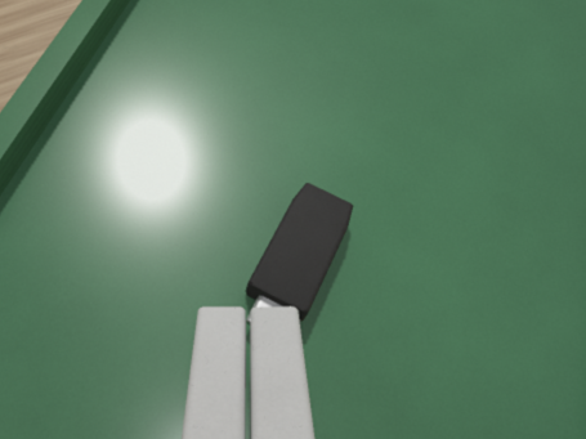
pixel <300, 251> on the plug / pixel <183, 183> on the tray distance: 4 centimeters
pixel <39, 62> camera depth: 14 centimeters
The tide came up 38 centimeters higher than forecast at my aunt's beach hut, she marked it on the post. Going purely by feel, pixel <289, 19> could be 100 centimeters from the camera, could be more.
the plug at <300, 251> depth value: 13 centimeters
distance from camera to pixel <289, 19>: 18 centimeters
